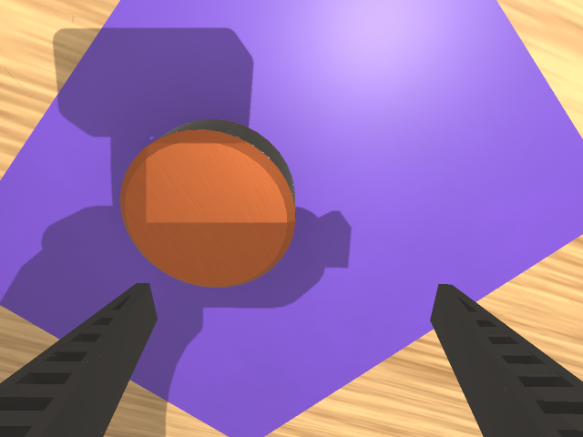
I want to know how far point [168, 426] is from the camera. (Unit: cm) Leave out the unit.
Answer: 28.9
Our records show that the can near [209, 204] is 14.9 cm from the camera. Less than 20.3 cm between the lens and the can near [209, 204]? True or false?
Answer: True.
